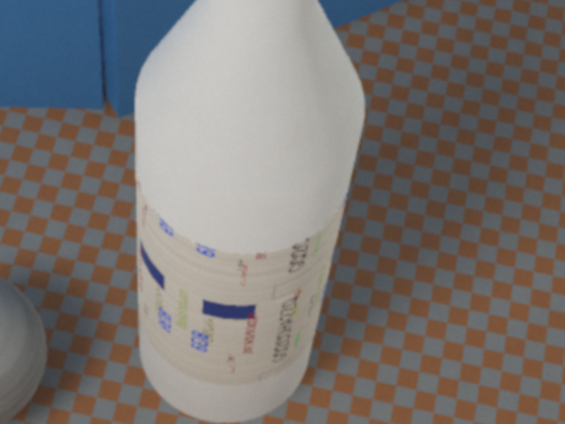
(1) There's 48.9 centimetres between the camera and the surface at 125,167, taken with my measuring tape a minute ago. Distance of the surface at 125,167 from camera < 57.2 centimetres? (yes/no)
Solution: Yes.
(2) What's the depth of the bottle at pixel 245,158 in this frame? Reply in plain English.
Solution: That's 31.8 centimetres.
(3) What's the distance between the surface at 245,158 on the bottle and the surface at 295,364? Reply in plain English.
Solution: Straight line: 12.5 centimetres.
